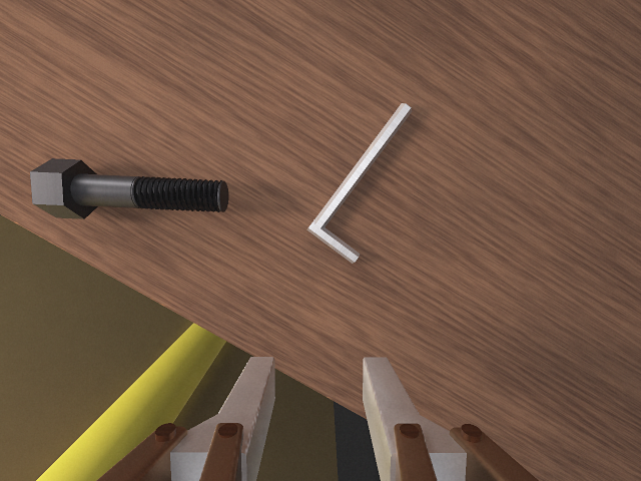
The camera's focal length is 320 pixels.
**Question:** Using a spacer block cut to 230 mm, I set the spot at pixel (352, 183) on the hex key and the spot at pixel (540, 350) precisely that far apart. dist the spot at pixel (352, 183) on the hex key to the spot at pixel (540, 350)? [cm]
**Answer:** 23 cm.

